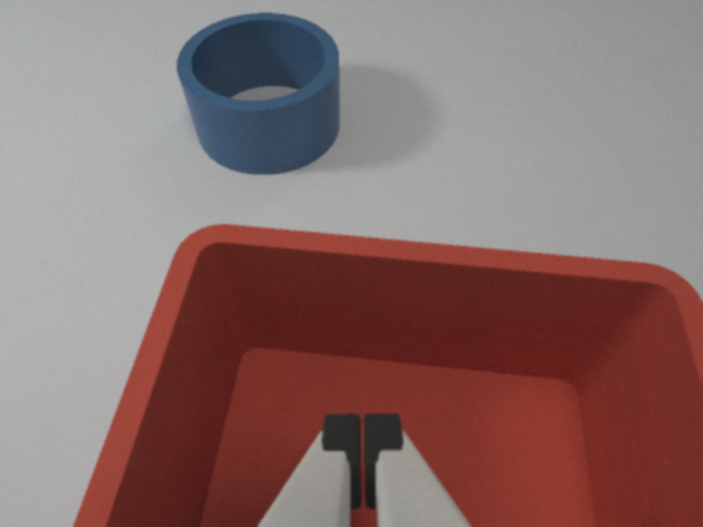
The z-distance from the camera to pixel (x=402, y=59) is 37 cm.
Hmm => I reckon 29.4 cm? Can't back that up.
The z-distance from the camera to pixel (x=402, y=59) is 37 cm.
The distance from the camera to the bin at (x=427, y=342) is 21.5 cm.
